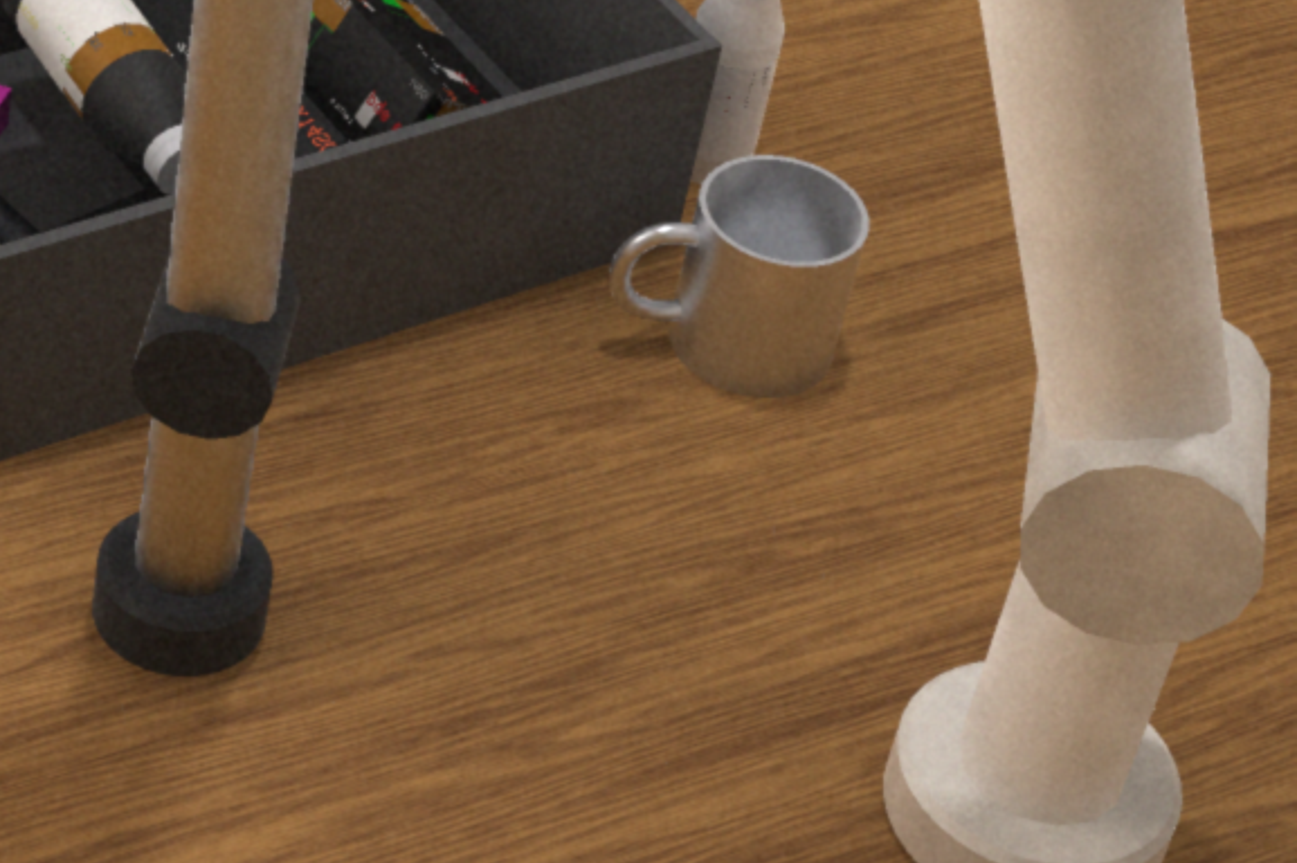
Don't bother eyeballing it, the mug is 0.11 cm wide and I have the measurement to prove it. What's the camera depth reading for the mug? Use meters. 1.67 m
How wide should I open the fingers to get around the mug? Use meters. It looks closer to 0.11 m, so I'd double-check that 0.11 cm.
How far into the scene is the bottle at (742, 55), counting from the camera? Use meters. 1.77 m
